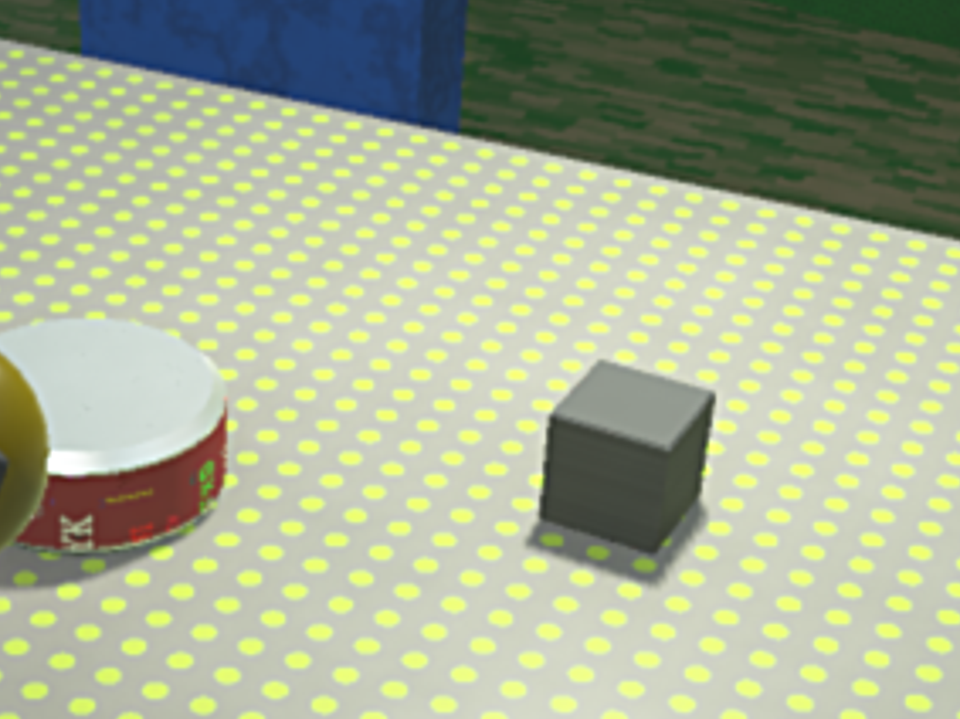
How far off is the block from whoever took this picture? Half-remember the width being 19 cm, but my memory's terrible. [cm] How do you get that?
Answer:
Actual span ≈ 4.8 cm
Edge pixels: (547, 434), (701, 478)
Span in the image = sqrt((701 - 547)^2 + (478 - 434)^2) = 160 px
Focal length ≈ 2160 px
Distance = focal length * actual span / span in the image = 2160 * 4.8 / 160 = 64.8 cm
